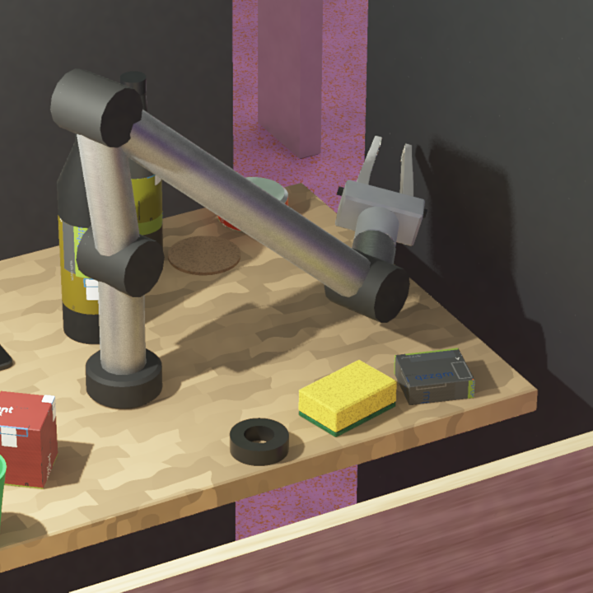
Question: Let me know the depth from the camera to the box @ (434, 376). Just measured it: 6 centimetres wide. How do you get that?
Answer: Physical size = 6.0 cm (as stated)
Edges: (398, 380), (470, 372)
Apparent size = √((470 - 398)² + (380 - 372)²) = 72 px
Focal length ≈ 2660 px
Depth = focal length · physical size / apparent size = 2660 · 6.0 / 72 = 221.7 cm
